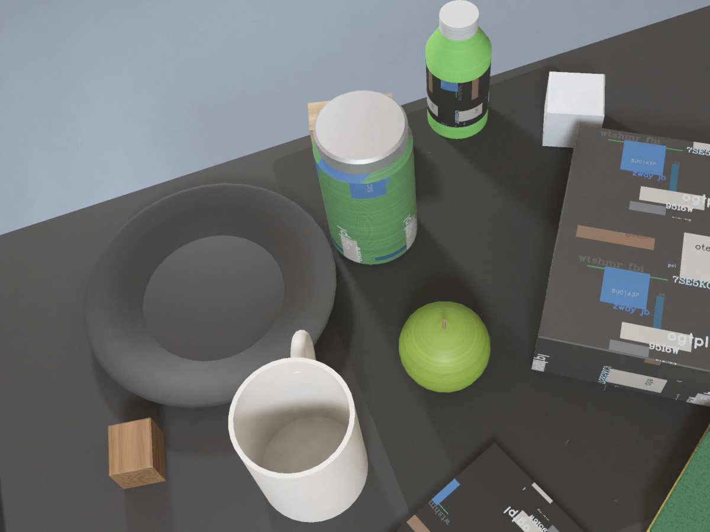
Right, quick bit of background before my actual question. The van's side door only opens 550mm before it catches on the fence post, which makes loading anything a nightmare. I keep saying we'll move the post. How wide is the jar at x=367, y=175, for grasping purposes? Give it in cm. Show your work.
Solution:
Distance from the camera ≈ 60.5 cm
Edges: (319, 180), (414, 174)
Apparent span = √((414 - 319)² + (180 - 174)²) = 95 px
Focal length ≈ 850 px
True span = distance from the camera · apparent span / focal length = 60.5 · 95 / 850 = 6.8 cm
